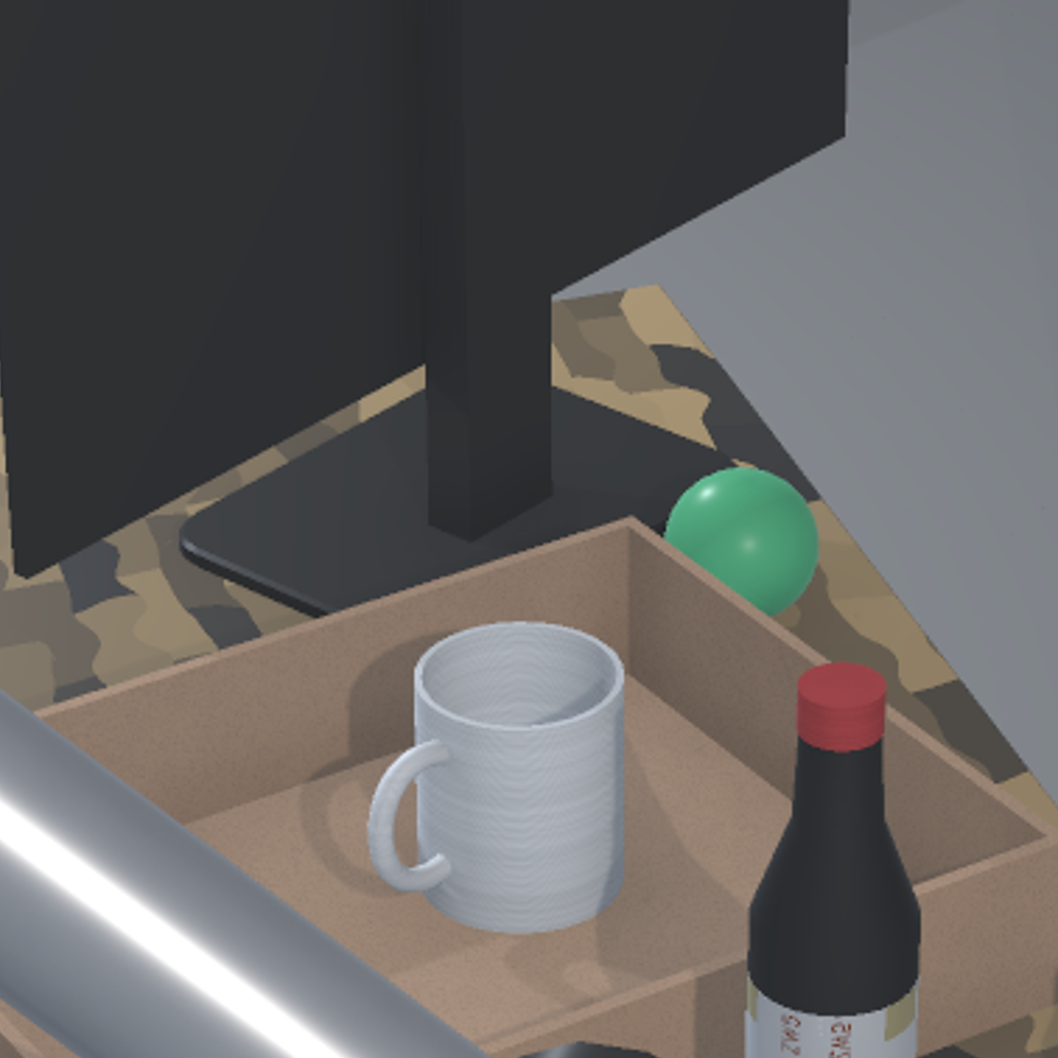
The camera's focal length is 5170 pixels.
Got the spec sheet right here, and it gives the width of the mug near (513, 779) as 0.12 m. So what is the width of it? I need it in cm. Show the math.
Real span = 12.0 cm (your figure)
There's nothing to calculate: the width is 12.0 cm.
